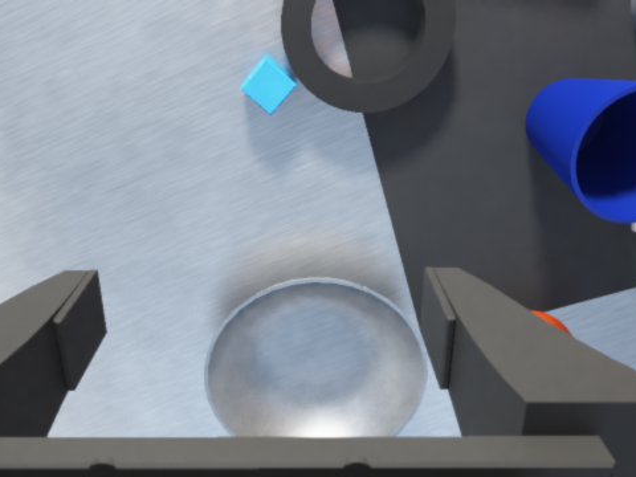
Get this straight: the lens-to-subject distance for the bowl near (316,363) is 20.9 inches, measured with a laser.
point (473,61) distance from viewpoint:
17.4 inches
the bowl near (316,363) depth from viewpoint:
20.9 inches
